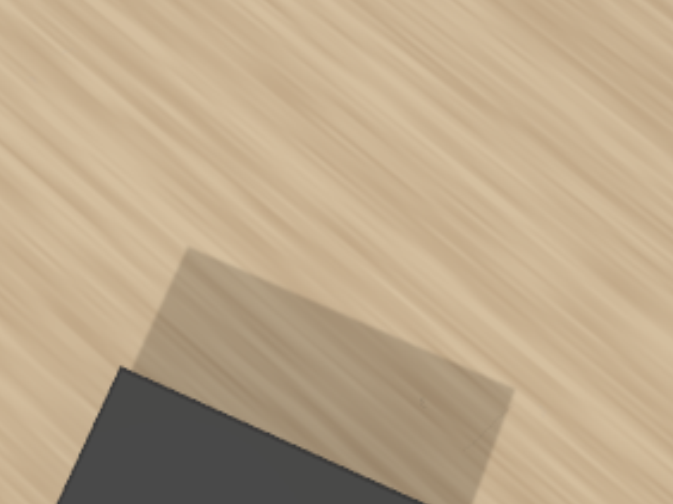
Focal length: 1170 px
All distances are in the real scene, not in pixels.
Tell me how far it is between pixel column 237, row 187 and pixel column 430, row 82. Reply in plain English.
Somewhere around 1.9 in.
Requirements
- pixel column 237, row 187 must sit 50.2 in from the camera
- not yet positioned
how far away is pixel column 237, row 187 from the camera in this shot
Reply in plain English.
Pixel column 237, row 187 sits about 9.9 in away.
